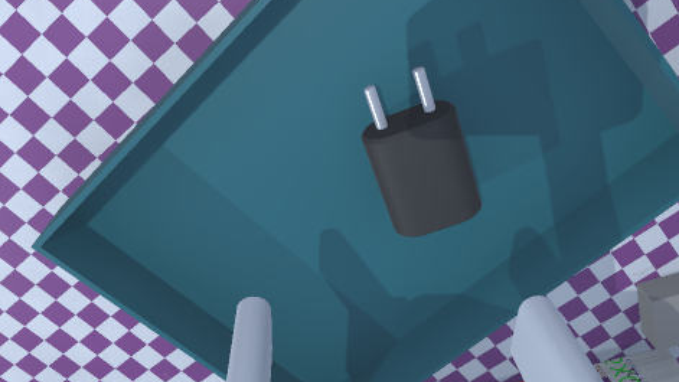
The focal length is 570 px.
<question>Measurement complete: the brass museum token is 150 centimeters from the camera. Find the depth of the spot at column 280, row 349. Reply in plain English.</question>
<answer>About 27.9 centimeters.</answer>
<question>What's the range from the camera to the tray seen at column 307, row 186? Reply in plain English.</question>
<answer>Depth: 24 centimeters.</answer>
